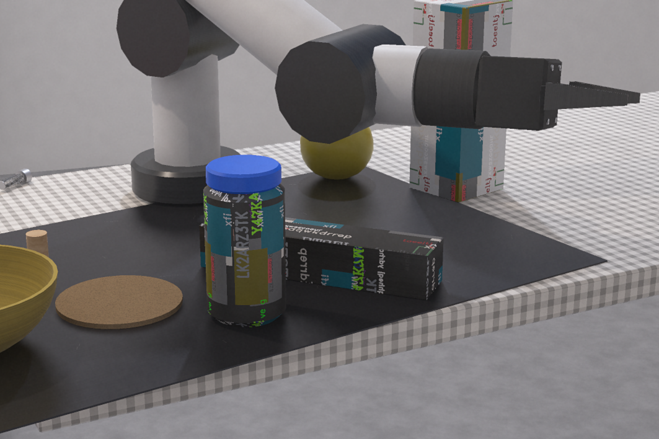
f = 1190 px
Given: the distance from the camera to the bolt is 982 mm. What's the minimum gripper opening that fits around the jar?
47 mm
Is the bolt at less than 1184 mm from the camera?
yes
